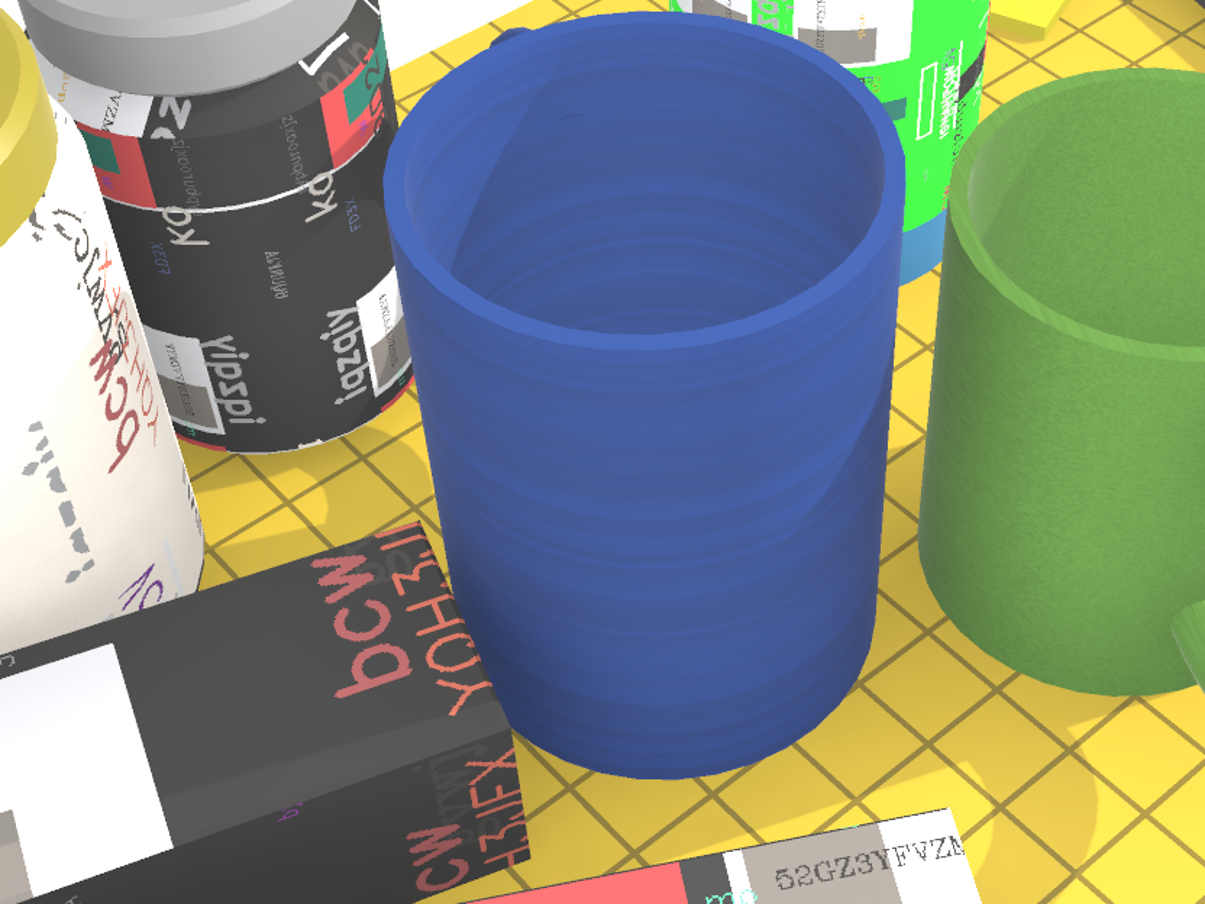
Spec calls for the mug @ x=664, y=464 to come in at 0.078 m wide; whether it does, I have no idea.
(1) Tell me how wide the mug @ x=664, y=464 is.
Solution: The mug @ x=664, y=464 measures 0.071 m across.
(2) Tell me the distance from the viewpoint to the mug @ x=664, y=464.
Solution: Seen from the camera, the mug @ x=664, y=464 lies at a depth of 0.288 m.
